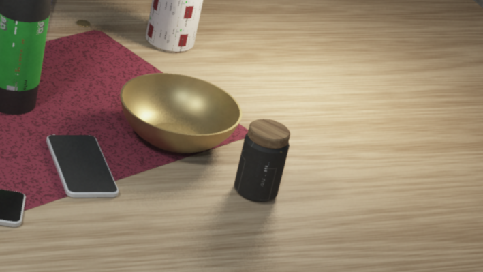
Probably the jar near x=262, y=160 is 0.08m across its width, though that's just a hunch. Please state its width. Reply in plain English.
Probably around 0.06m.
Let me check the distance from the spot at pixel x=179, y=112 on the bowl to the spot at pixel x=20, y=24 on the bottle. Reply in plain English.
About 0.29m.
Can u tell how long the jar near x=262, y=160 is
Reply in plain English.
Around 0.11m long.
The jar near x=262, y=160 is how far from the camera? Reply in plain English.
Depth: 1.95m.
